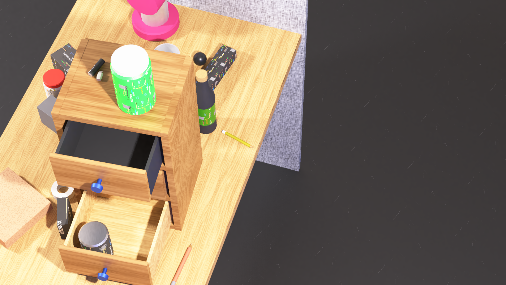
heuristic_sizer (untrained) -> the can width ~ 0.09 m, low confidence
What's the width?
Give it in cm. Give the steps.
Distance from the camera ≈ 250.2 cm
Opposite edges: (79, 232), (110, 239)
Size in pixels = √((110 − 79)² + (239 − 232)²) = 32 px
Focal length ≈ 1020 px
Physical size = distance from the camera × size in pixels ÷ focal length = 250.2 × 32 ÷ 1020 = 7.8 cm
